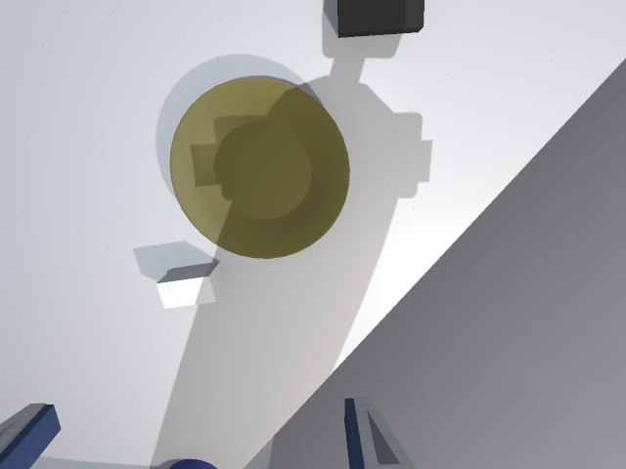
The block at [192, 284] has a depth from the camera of 38.5 cm.
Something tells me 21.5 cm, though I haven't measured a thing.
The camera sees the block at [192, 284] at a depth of 38.5 cm.
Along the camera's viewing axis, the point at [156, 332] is 45.5 cm out.
